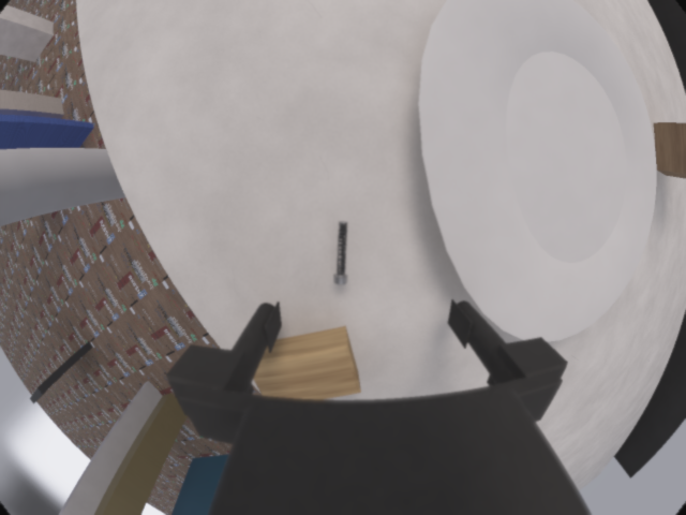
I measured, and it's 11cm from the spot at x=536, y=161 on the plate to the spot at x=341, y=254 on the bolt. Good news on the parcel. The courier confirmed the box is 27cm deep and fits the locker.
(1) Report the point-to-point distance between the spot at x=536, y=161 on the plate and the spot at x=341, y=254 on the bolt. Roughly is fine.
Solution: 11cm
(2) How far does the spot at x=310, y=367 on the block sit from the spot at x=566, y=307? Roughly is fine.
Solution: I get 15cm.
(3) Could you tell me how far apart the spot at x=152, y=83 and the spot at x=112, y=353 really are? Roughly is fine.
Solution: Straight line: 159cm.
